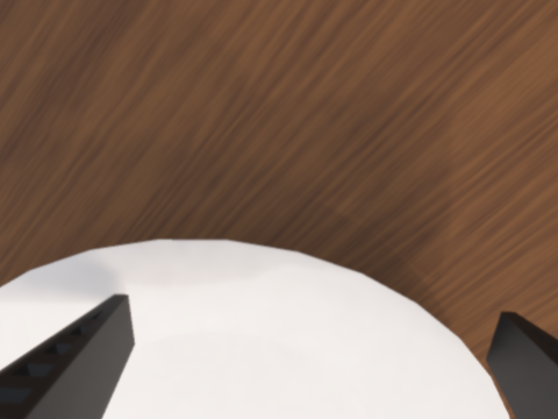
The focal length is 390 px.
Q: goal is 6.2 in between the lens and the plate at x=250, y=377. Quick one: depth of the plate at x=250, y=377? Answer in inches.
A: The camera is separated from the plate at x=250, y=377 by 5.6 in.
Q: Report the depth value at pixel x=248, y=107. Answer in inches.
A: Pixel x=248, y=107 is at a depth of 4.4 in.
